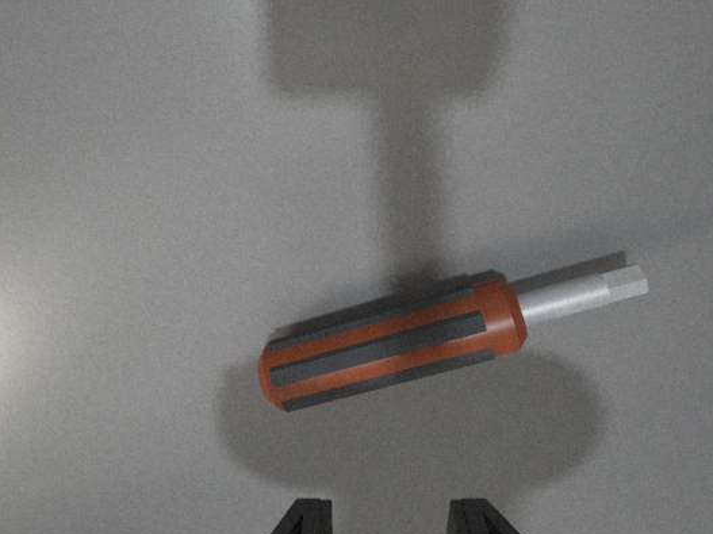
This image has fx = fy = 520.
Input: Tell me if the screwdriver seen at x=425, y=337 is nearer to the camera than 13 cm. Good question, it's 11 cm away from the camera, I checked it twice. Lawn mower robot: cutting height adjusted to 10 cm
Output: yes
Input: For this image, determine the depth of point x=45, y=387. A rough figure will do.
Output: Depth: 14 cm.
